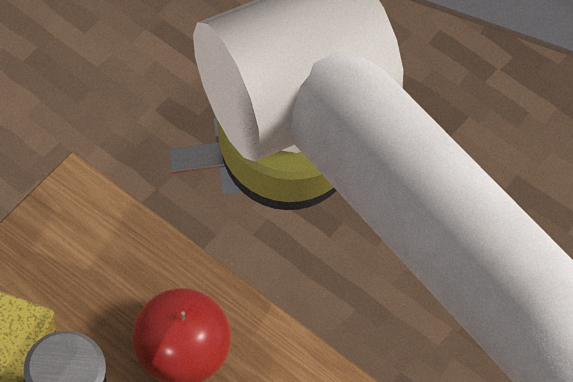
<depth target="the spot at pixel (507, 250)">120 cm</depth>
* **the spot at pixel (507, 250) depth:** 120 cm.
